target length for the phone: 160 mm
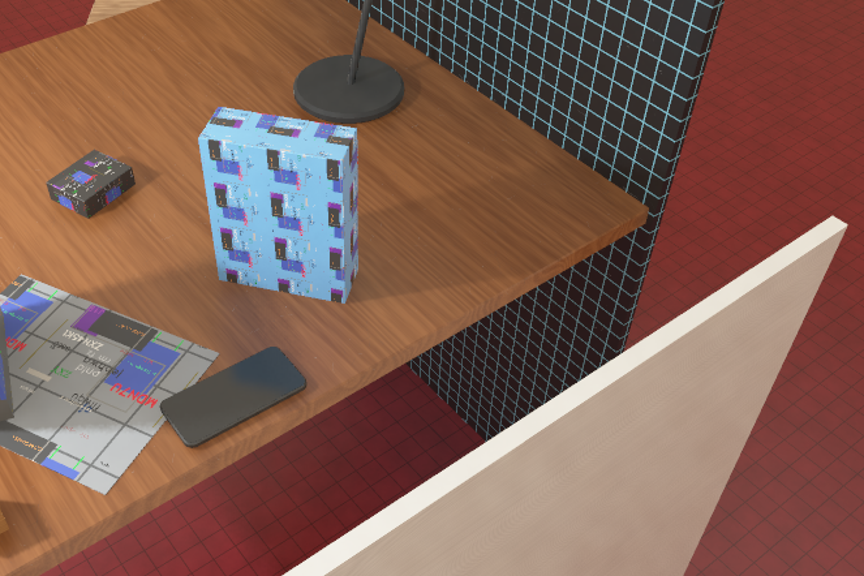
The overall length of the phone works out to 147 mm.
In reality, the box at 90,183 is 95 mm wide.
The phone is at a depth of 1057 mm.
